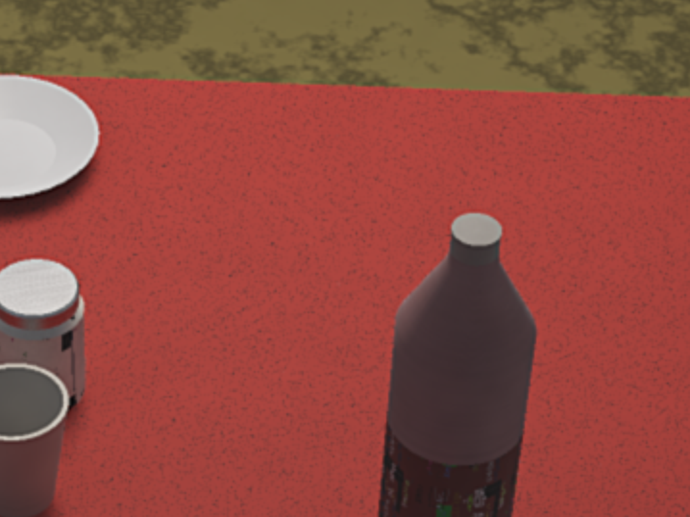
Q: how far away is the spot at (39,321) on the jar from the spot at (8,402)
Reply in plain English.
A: Taking depth into account, the spot at (39,321) on the jar and the spot at (8,402) are 0.2 ft apart.
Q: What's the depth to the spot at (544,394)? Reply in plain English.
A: Seen from the camera, the spot at (544,394) lies at a depth of 6.1 ft.
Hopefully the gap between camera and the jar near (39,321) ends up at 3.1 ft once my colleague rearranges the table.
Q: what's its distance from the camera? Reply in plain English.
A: The camera sees the jar near (39,321) at a depth of 5.7 ft.
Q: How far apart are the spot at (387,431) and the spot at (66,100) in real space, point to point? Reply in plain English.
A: Between the spot at (387,431) and the spot at (66,100), the distance is 1.9 ft.
